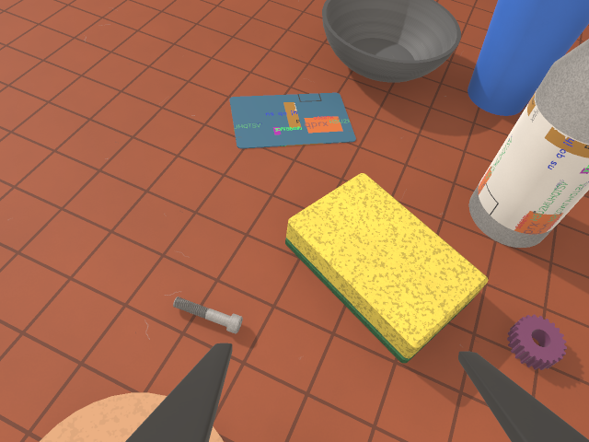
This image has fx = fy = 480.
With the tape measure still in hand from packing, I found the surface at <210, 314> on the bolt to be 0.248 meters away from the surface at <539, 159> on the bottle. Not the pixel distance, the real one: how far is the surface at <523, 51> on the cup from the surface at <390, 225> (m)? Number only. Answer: 0.22
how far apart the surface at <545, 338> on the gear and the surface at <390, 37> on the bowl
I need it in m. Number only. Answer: 0.367
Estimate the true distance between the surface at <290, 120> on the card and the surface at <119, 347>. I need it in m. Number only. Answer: 0.256
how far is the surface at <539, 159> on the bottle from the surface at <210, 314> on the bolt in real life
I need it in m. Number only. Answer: 0.248
